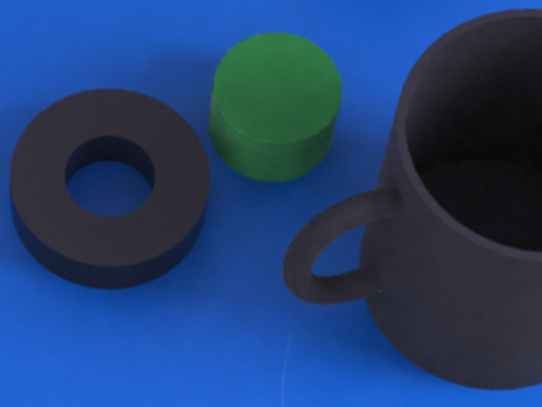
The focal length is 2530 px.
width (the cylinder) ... 0.045 meters
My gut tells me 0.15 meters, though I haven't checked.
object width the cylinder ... 0.045 meters
